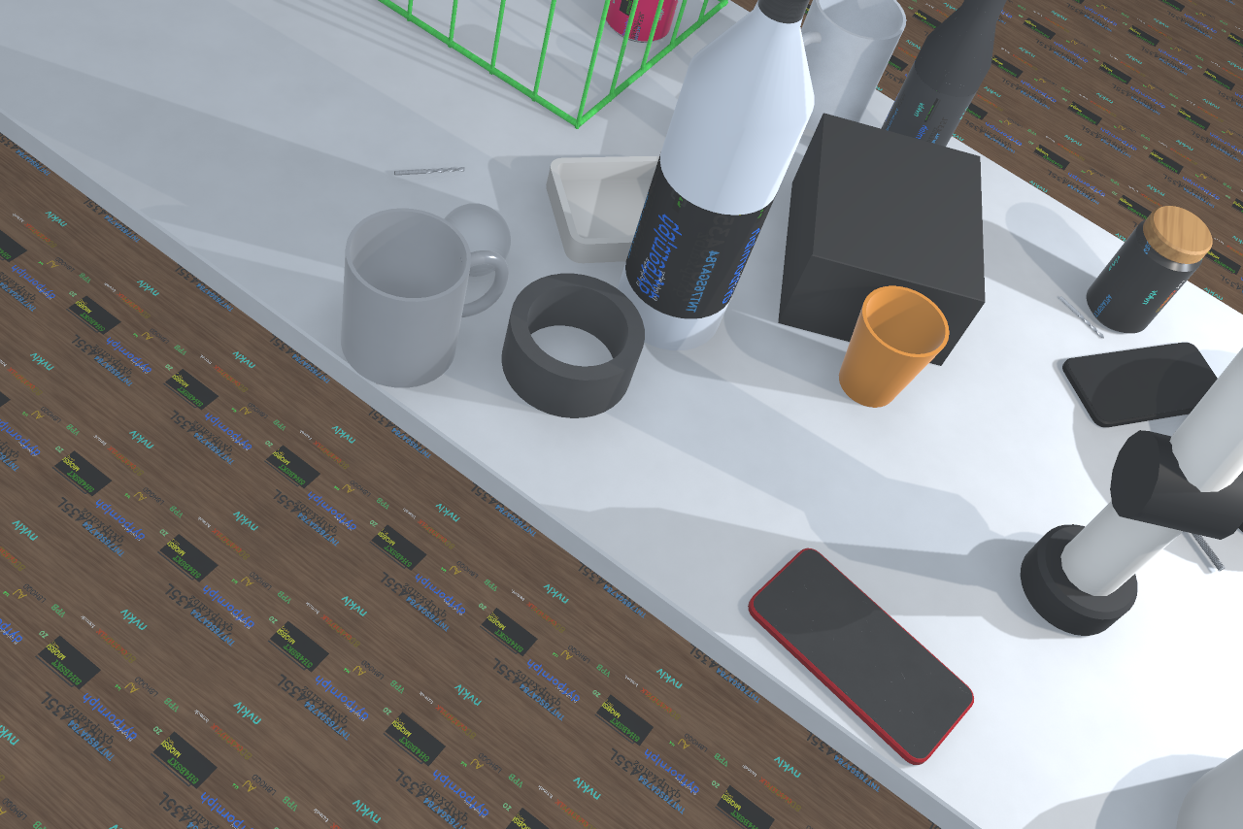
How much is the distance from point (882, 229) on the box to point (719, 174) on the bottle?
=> 214 millimeters.
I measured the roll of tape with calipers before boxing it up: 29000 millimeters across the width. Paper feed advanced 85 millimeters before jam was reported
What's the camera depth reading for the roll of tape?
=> 974 millimeters.
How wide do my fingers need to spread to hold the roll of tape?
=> About 97 millimeters, going by the photo. Is 29000 millimeters a typo?
